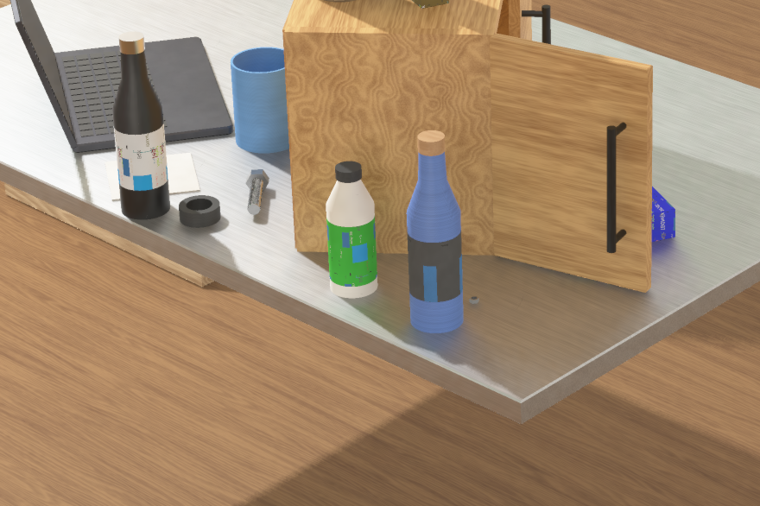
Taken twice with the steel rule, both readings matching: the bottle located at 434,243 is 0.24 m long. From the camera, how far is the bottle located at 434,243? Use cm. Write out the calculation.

Physical size ≈ 24.0 cm, as given
Edge pixels: (431, 130), (437, 332)
Apparent size = √((437 - 431)² + (332 - 130)²) = 202 px
Focal length ≈ 2630 px
Depth = focal length · physical size / apparent size = 2630 · 24.0 / 202 = 312.5 cm
